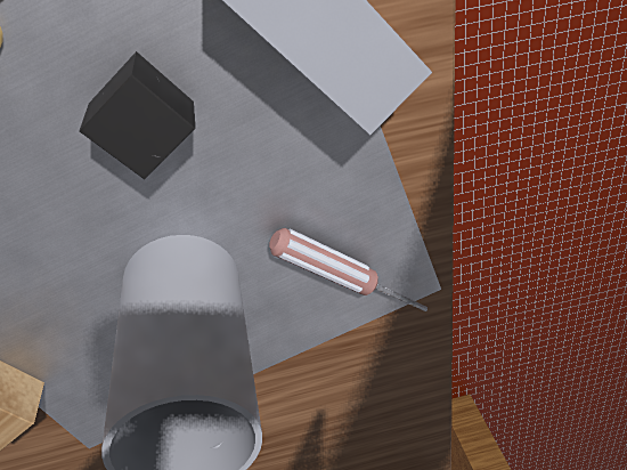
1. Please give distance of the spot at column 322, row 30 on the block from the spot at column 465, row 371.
145 cm
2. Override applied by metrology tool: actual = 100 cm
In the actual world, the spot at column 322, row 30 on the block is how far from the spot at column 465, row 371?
100 cm
